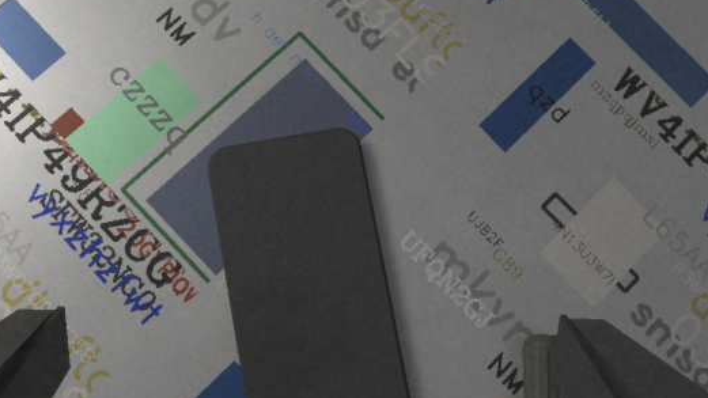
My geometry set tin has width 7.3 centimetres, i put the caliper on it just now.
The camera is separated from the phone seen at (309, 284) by 35.6 centimetres.
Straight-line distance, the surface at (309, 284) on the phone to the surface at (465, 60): 14.4 centimetres.
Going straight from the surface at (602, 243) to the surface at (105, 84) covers 26.8 centimetres.
